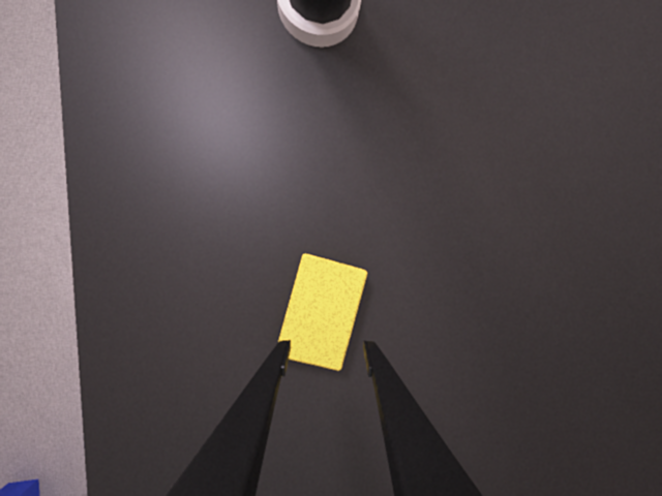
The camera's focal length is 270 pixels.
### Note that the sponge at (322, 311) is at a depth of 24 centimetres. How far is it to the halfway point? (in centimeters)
12 centimetres.

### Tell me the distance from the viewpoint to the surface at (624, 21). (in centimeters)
Around 29.7 centimetres.

